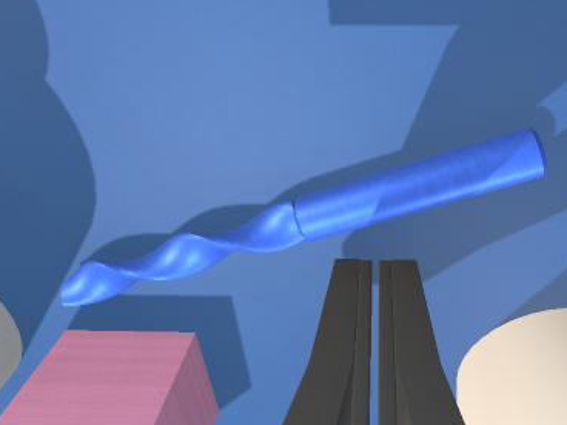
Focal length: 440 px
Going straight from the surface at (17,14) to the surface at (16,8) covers 0.1 centimeters.
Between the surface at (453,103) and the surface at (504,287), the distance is 4.5 centimeters.
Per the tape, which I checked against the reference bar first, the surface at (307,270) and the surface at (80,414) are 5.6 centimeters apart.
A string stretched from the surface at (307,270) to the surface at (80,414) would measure 5.6 centimeters.
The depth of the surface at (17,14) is 8.1 centimeters.
